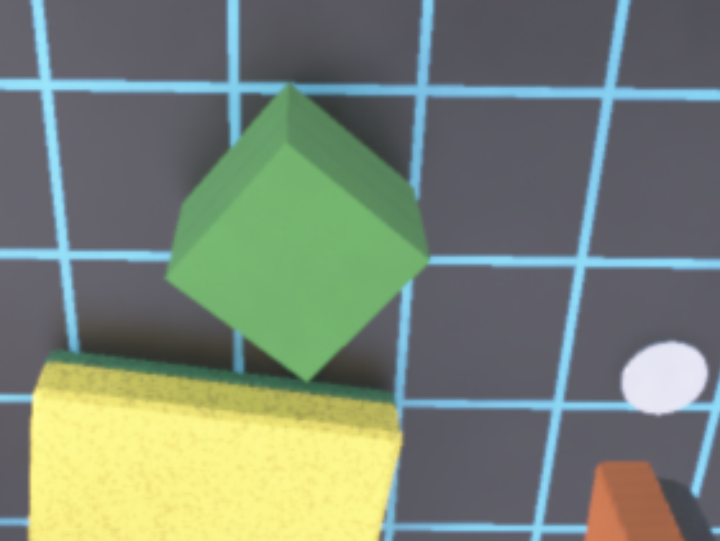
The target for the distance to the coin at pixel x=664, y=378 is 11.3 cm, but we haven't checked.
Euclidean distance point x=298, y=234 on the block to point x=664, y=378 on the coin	13.5 cm.
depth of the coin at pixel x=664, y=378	33.2 cm.
